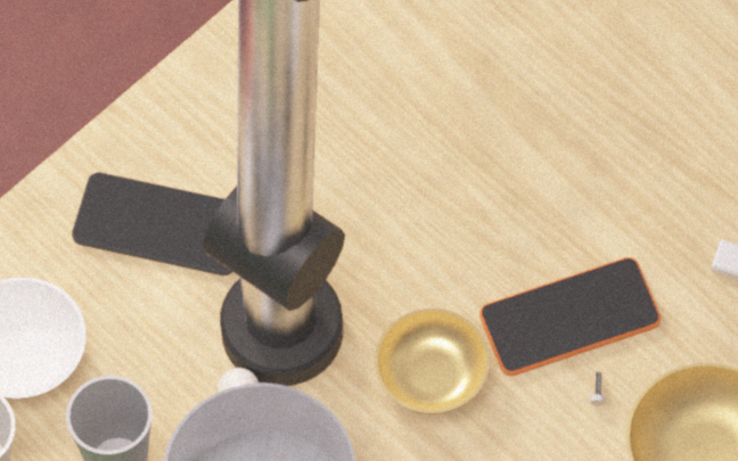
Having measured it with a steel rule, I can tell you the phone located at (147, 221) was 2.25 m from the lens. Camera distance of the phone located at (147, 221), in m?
2.25
